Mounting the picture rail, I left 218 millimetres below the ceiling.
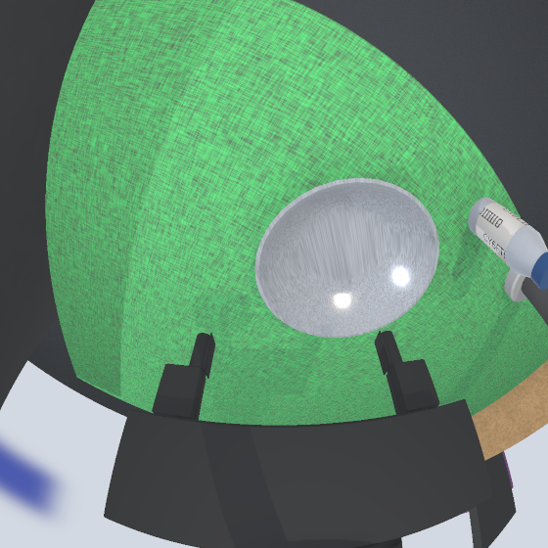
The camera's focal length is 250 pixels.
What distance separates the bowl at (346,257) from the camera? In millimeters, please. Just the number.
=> 236
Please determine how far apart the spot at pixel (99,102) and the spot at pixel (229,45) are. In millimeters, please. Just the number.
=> 130
